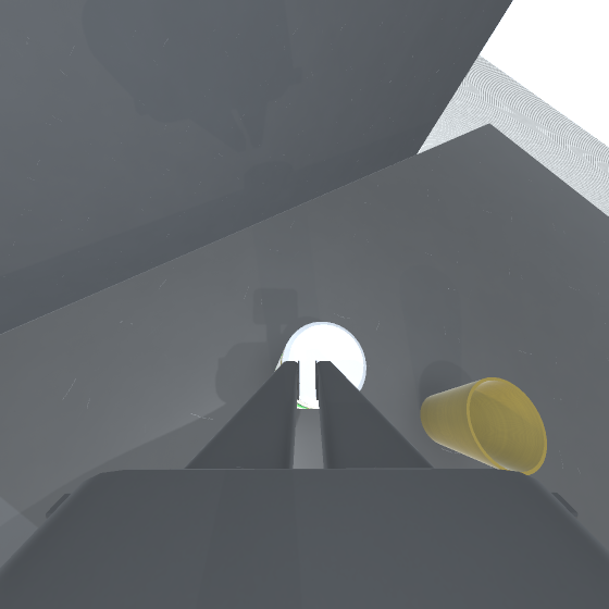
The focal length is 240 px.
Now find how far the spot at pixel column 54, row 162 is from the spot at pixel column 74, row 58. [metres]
0.111
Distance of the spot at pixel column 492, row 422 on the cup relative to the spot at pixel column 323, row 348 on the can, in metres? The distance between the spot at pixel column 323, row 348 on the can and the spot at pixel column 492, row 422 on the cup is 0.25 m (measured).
0.25
